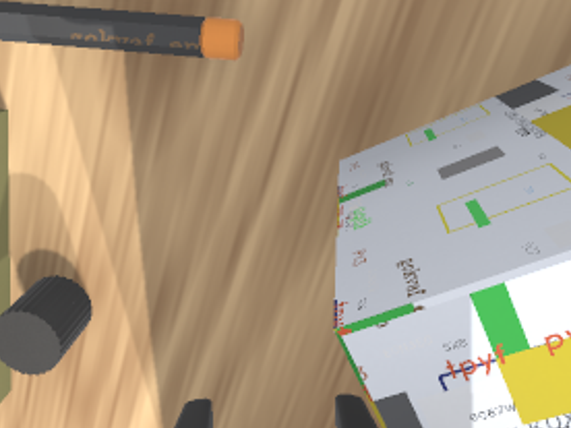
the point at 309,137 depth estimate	15.1 centimeters
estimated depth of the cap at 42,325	15.6 centimeters
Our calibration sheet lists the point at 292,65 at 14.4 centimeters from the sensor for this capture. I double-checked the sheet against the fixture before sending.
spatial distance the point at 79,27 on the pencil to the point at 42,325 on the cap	8 centimeters
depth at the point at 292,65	14.4 centimeters
